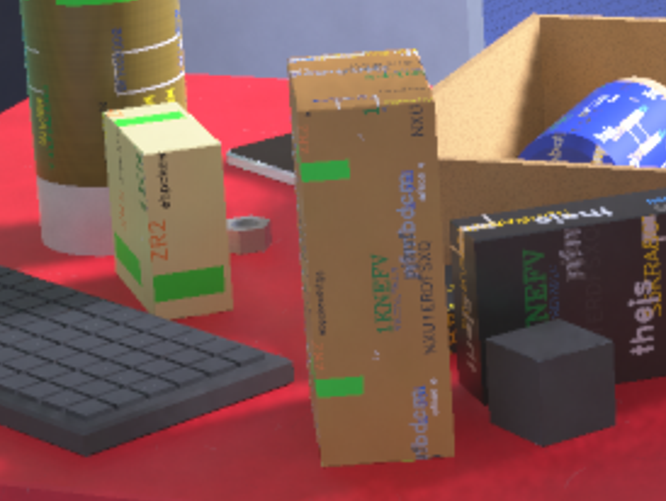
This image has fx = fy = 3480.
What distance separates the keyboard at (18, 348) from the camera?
around 1.74m

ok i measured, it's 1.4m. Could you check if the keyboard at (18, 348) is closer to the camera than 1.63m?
yes

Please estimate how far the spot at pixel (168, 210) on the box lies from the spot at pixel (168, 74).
around 0.11m

